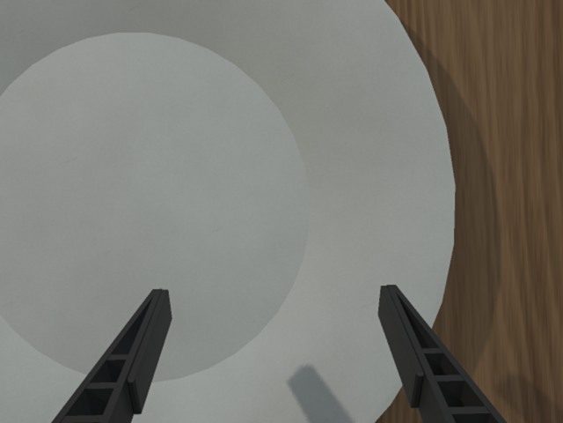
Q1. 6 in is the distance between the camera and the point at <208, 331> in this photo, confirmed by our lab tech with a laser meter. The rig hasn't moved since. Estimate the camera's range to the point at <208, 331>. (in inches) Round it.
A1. 6

